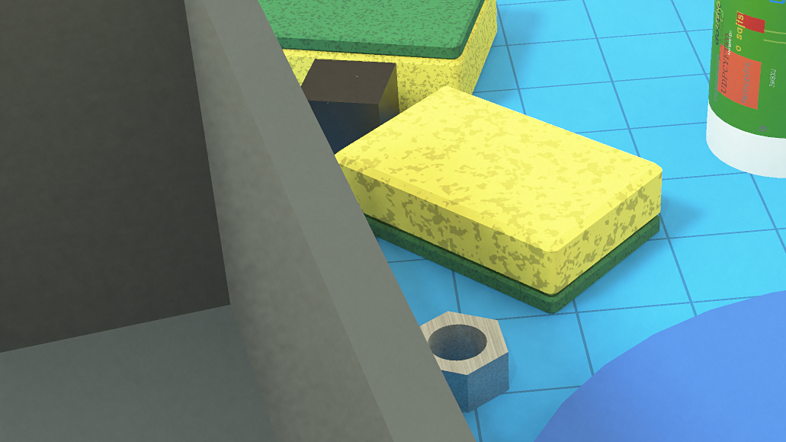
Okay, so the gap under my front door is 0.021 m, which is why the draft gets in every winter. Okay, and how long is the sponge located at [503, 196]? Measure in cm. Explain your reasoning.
Distance ≈ 50.7 cm
Opposite edges: (350, 145), (634, 250)
Apparent span = √((634 - 350)² + (250 - 145)²) = 303 px
Focal length ≈ 1630 px
True span = distance × apparent span / focal length = 50.7 × 303 / 1630 = 9.4 cm
